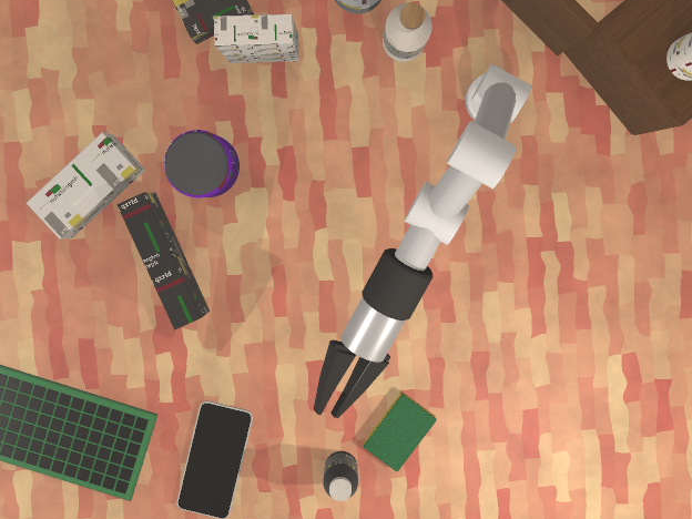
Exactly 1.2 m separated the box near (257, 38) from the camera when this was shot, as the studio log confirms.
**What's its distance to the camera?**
1.2 m

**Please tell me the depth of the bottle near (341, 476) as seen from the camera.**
1.29 m

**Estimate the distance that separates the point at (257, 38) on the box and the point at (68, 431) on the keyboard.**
0.52 m

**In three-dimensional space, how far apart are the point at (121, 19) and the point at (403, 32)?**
0.36 m

